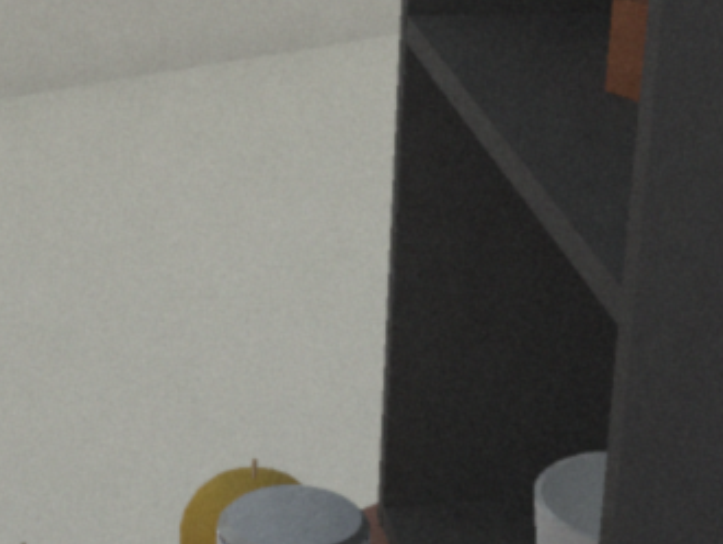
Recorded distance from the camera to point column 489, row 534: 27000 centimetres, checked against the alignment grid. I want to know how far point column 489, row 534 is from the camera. About 113.4 centimetres, going by the photo. Is 27000 centimetres a typo?
